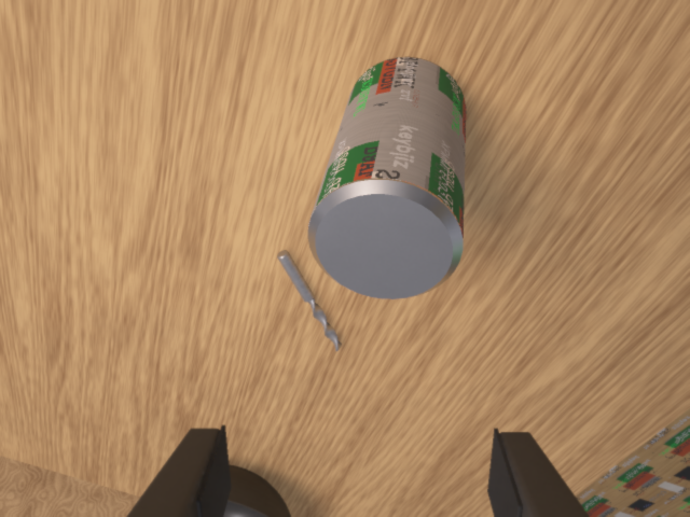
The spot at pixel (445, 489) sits 618 millimeters from the camera.
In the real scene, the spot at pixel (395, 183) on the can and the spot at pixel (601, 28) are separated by 150 millimeters, point to point.
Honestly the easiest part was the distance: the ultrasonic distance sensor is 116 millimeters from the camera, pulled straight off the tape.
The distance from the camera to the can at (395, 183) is 240 millimeters.
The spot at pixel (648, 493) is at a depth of 1669 millimeters.
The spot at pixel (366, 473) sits 622 millimeters from the camera.
